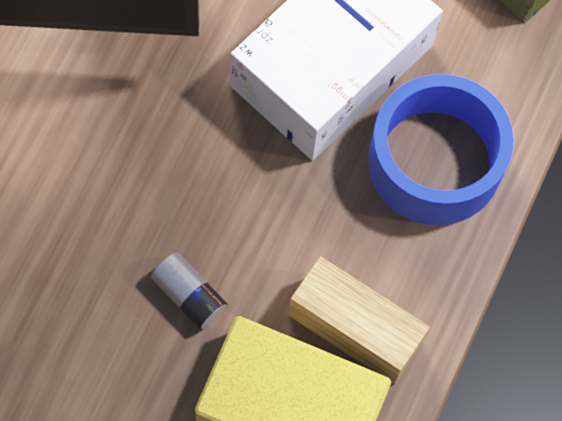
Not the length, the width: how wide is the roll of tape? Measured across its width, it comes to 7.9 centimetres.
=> Width-wise, the roll of tape comes in at 7.9 centimetres.
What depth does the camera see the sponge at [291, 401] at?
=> The depth of the sponge at [291, 401] is 92.5 centimetres.
